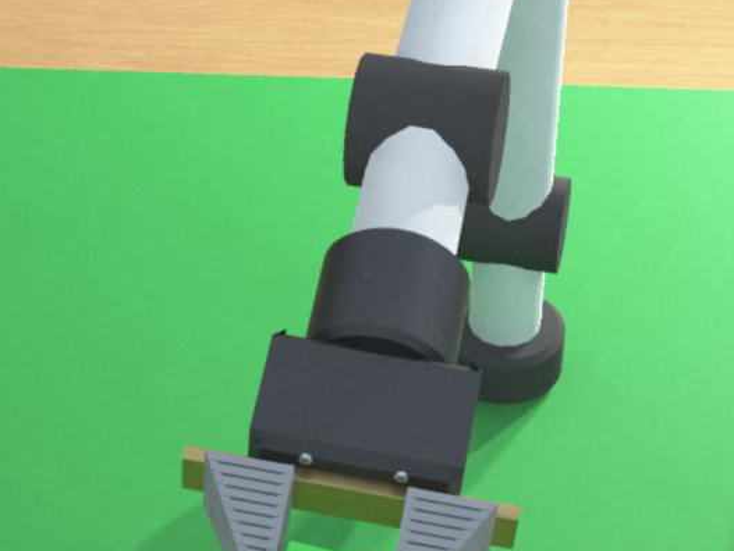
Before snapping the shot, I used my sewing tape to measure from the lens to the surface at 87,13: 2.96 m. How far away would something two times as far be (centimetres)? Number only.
592
